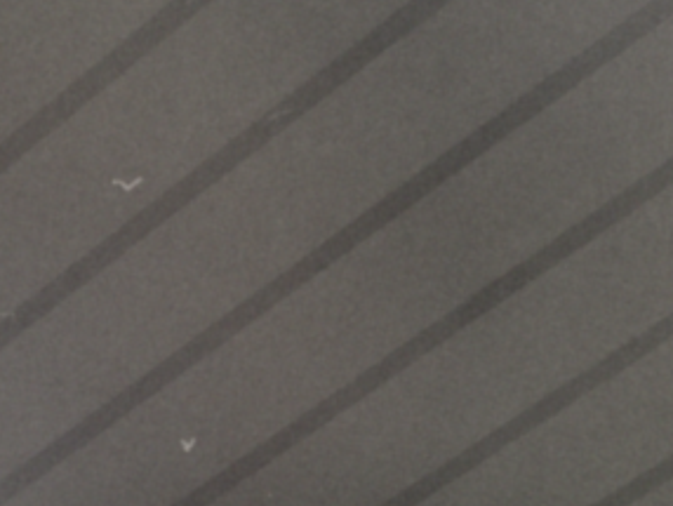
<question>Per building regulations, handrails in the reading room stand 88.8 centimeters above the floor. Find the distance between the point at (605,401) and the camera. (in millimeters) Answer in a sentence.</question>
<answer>Measured from the camera, the point at (605,401) is 151 mm away.</answer>
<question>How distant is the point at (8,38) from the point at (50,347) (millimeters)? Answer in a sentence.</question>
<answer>Measured point to point, the point at (50,347) and the point at (8,38) are 43 mm apart.</answer>
